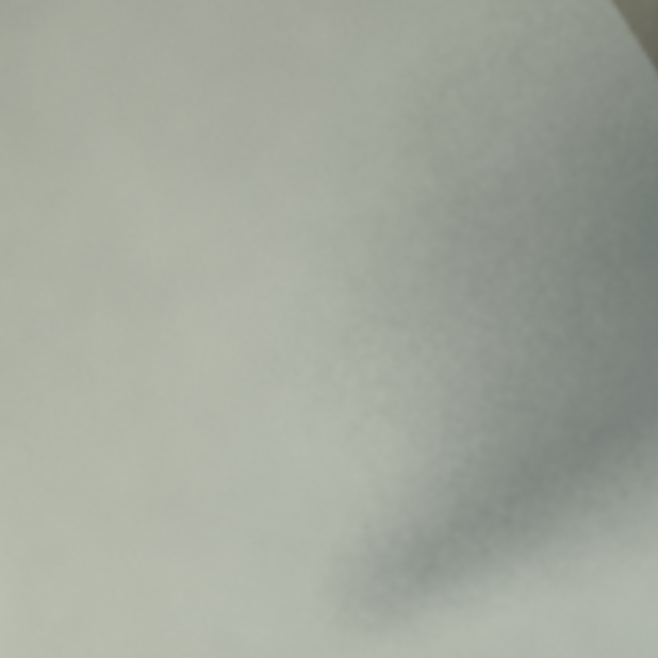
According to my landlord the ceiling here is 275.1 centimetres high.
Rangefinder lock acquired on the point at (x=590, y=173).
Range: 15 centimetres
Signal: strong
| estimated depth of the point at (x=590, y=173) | 15 centimetres |
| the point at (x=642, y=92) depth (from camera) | 15 centimetres |
